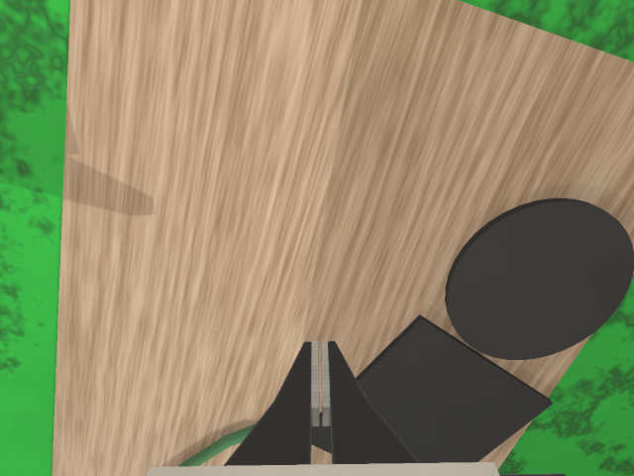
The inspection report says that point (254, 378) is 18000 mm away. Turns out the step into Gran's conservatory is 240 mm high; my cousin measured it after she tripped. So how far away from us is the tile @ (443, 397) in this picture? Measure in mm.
229 mm
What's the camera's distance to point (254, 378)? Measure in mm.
I think there's been a mix-up: it looks like 222 mm, not 18000 mm.
